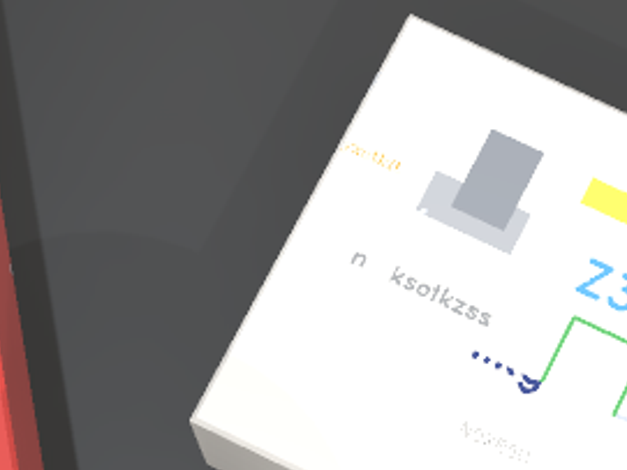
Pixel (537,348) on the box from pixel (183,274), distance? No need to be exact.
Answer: 7 centimetres
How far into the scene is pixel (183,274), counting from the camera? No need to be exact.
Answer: 54 centimetres
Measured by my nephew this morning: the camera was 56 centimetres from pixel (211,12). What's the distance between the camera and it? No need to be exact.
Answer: 56 centimetres
